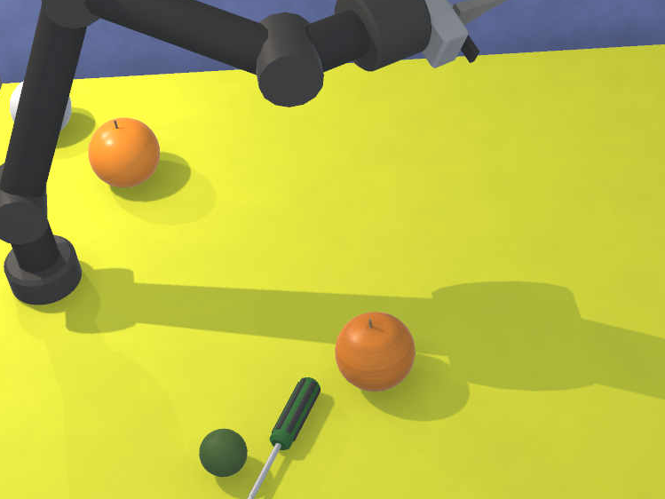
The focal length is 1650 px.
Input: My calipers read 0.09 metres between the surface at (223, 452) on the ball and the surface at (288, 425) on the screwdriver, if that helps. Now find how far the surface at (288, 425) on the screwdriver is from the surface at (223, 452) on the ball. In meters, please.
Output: 0.09 metres.
